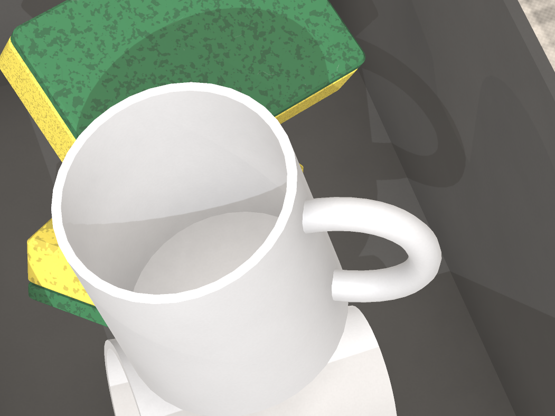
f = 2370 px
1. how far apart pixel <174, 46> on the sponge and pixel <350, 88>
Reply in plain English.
In the real scene, pixel <174, 46> on the sponge and pixel <350, 88> are separated by 0.152 m, point to point.
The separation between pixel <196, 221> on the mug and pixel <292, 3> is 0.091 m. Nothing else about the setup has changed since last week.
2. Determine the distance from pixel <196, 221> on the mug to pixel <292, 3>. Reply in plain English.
The Euclidean distance from pixel <196, 221> on the mug to pixel <292, 3> measures 0.091 m.
